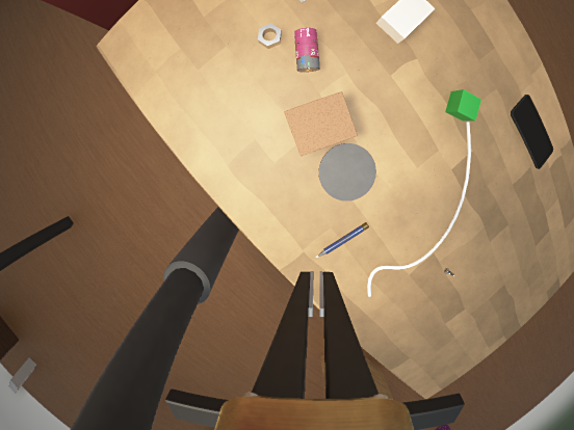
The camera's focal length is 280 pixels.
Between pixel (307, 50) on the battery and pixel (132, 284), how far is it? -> 1508mm
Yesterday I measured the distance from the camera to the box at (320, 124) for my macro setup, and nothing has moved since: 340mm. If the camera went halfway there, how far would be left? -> 170mm
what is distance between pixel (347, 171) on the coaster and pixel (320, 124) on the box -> 101mm
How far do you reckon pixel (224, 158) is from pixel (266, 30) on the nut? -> 202mm
